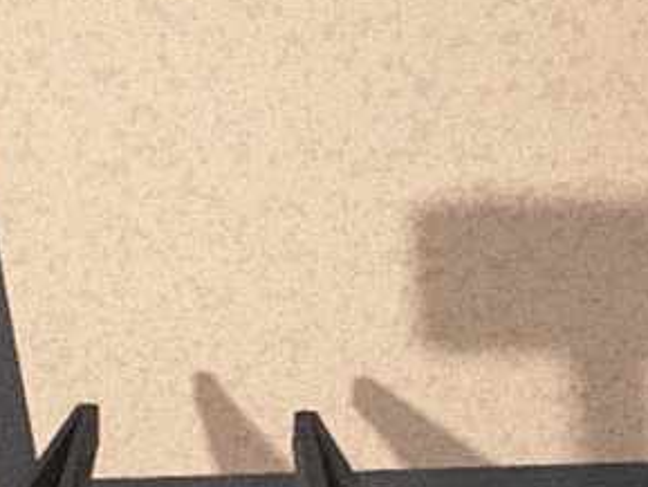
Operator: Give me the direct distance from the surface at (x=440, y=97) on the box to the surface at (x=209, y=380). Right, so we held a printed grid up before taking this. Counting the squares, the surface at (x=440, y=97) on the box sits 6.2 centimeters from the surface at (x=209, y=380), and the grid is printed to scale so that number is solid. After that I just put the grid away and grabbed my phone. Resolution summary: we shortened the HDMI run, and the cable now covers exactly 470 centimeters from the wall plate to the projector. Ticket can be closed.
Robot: 6.2 centimeters.
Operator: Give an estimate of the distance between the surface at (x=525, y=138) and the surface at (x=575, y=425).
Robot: Roughly 5.8 centimeters.
